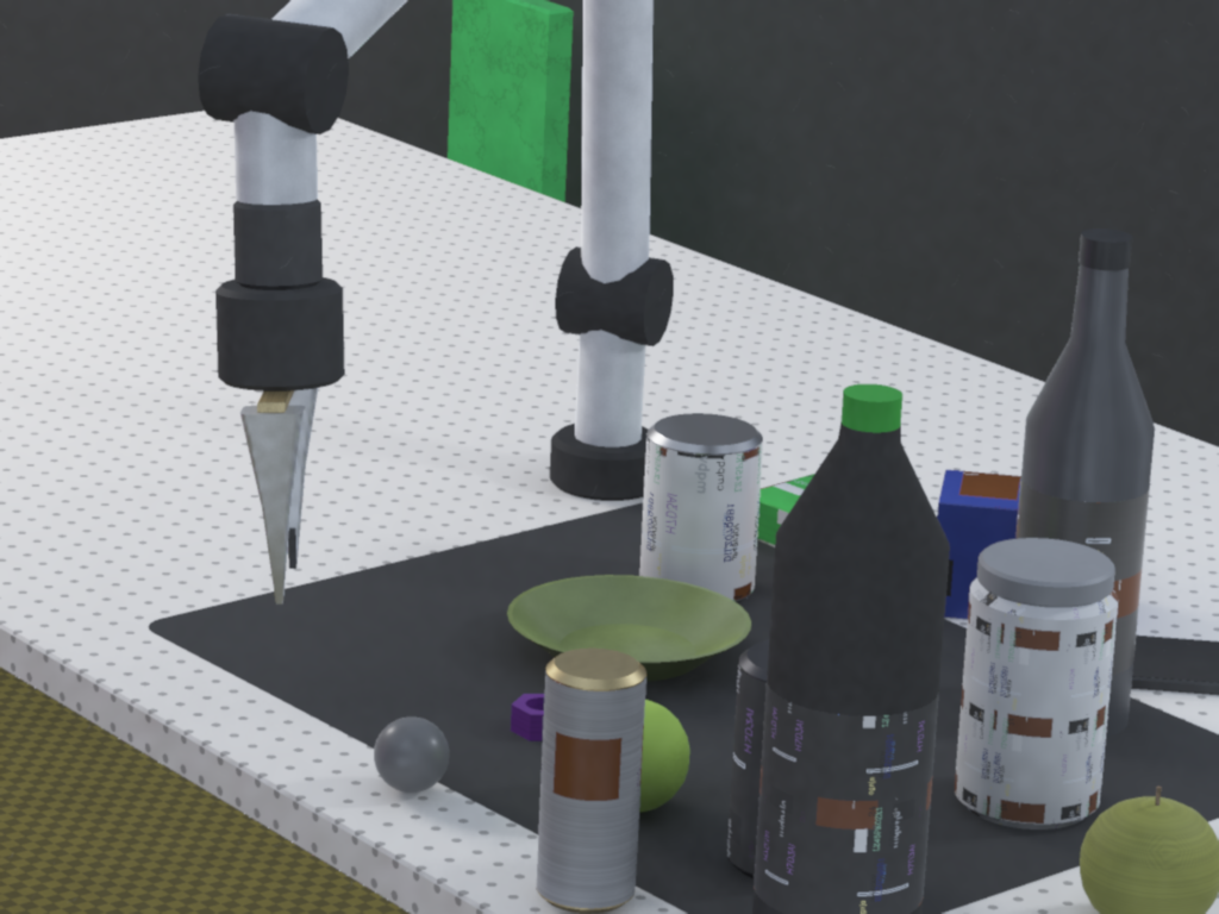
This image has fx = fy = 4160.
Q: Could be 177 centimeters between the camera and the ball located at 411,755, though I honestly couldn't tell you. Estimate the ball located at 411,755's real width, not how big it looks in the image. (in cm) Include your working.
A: Depth ≈ 234.0 cm
Endpoints: (374, 754), (448, 754)
Span in the image = 448 - 374 = 74 px
Actual span = depth × span in the image / focal length = 234.0 × 74 / 4160 = 4.2 cm
